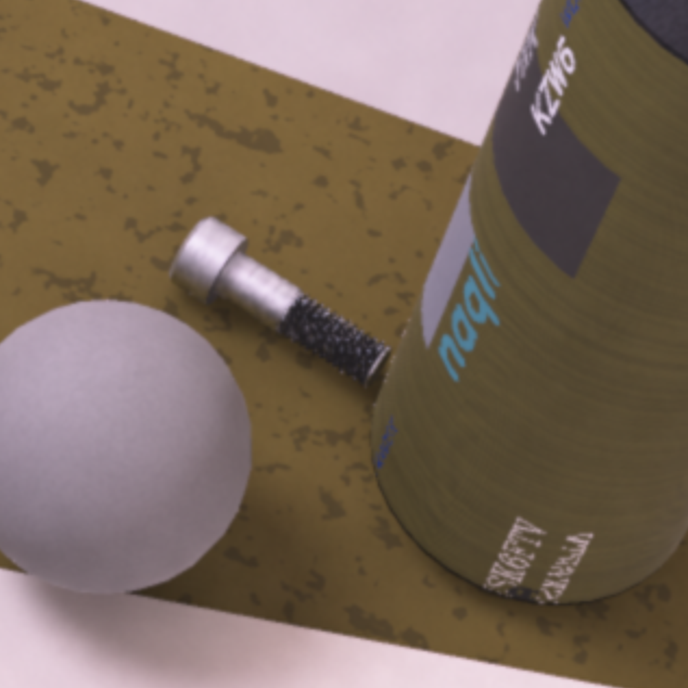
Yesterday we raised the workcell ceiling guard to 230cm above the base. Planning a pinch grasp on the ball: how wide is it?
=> Roughly 4.2cm.
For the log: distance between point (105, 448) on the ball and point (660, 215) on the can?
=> Roughly 8.8cm.
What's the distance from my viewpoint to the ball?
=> Roughly 48.7cm.
